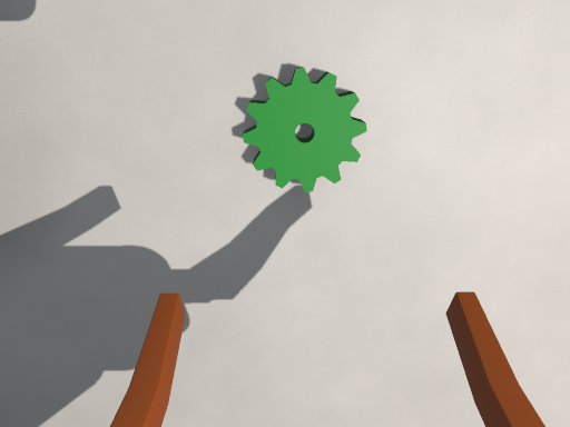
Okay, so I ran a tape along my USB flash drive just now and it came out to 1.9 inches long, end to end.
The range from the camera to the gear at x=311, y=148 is 7.4 inches.
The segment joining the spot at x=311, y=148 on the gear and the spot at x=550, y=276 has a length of 6 inches.
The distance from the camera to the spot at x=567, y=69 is 7.4 inches.
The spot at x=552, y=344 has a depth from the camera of 9.6 inches.
